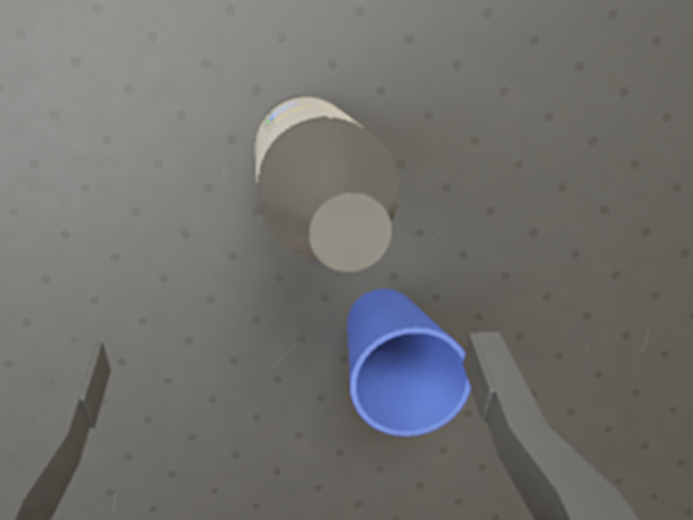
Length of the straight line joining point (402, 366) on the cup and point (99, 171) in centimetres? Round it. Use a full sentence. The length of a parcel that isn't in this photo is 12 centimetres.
The Euclidean distance from point (402, 366) on the cup to point (99, 171) measures 26 centimetres.
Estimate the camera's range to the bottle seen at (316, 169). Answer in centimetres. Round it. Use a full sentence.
The depth of the bottle seen at (316, 169) is 23 centimetres.
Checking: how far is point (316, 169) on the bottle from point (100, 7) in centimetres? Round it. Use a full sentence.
A string stretched from point (316, 169) on the bottle to point (100, 7) would measure 22 centimetres.
